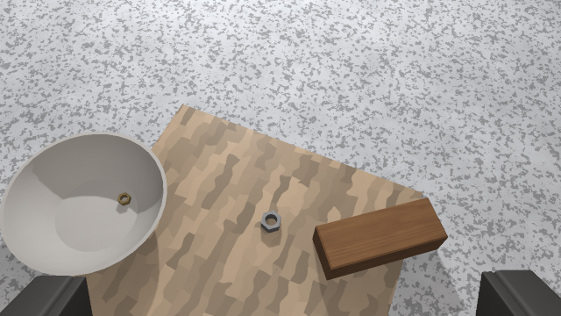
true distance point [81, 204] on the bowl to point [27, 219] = 0.043 meters
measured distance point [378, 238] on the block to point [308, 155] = 0.112 meters
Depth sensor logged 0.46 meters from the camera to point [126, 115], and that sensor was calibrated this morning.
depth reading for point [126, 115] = 0.46 meters
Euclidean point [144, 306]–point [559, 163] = 0.405 meters
